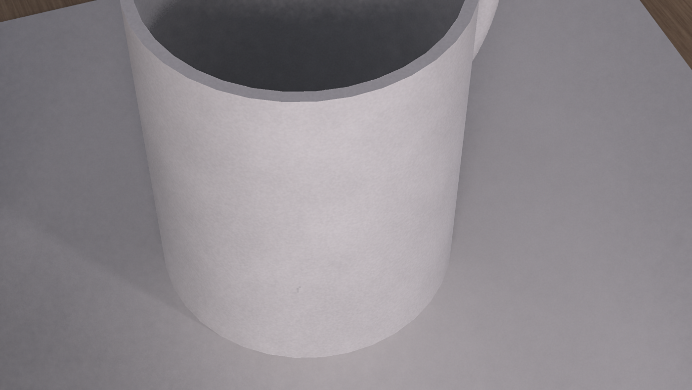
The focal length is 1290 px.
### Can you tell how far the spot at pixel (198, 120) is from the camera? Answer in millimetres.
Maybe 282 mm.

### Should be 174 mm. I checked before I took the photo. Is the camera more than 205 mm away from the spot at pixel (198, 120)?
Nope.

